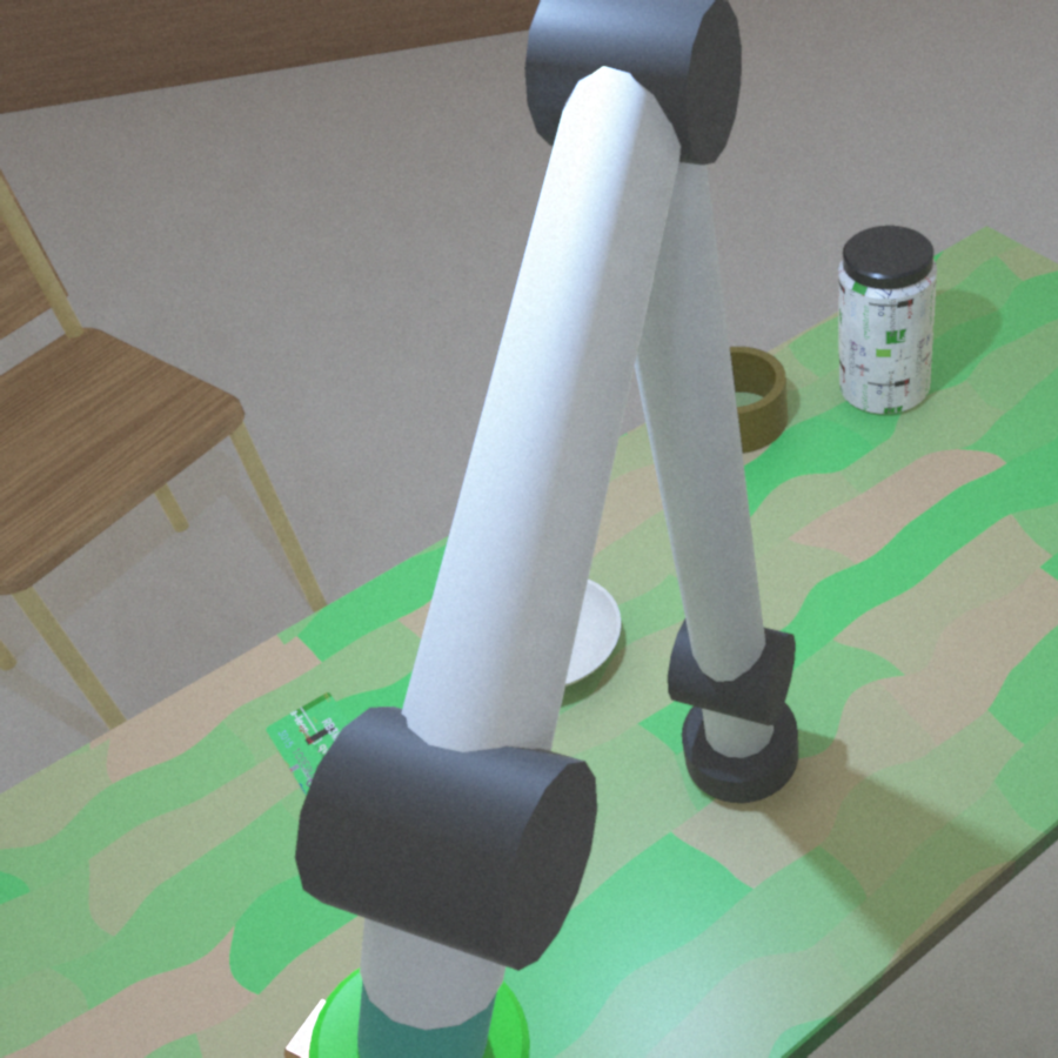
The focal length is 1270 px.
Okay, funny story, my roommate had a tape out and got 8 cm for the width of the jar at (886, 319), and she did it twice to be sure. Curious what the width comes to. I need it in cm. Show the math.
True span = 8.0 cm (from the question)
No estimate is needed, so the answer is 8.0 cm.
